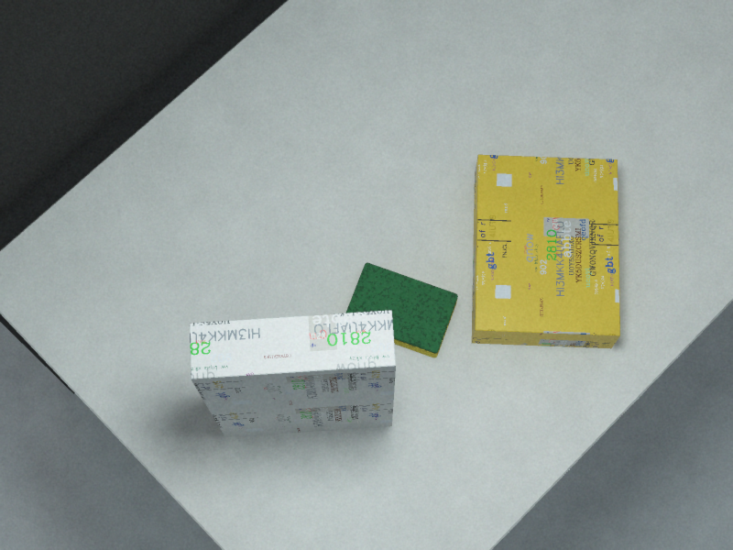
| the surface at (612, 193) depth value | 154 cm |
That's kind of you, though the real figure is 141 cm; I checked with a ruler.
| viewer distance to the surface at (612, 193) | 141 cm |
